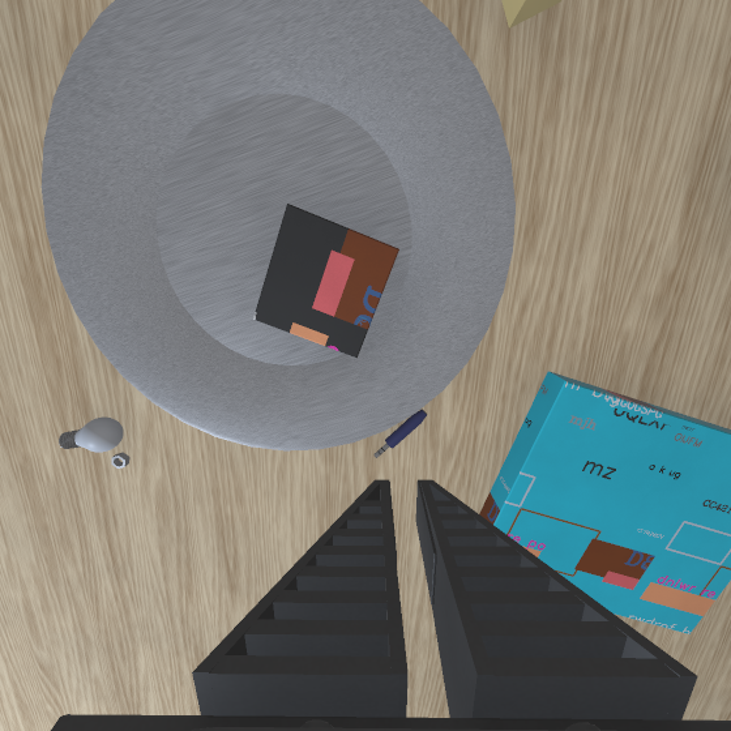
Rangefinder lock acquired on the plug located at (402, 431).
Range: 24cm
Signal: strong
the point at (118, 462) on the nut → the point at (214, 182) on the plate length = 21cm
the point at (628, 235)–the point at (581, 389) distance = 10cm
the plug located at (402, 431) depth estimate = 24cm
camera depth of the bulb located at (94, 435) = 23cm
